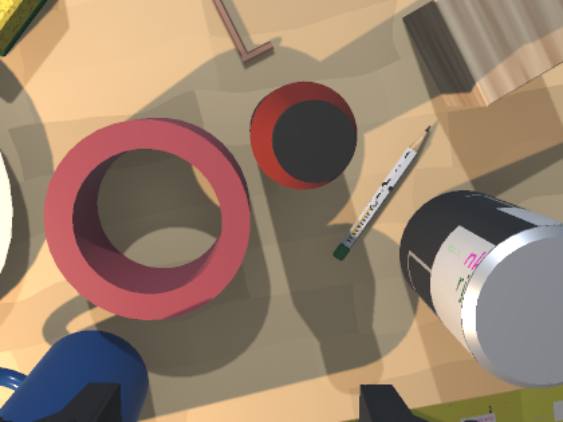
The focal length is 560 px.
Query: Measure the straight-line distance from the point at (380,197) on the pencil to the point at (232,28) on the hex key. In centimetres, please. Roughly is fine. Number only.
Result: 13
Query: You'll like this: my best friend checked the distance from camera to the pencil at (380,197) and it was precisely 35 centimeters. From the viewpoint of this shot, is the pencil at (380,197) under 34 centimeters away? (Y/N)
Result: N
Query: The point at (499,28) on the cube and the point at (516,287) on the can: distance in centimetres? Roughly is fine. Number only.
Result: 13
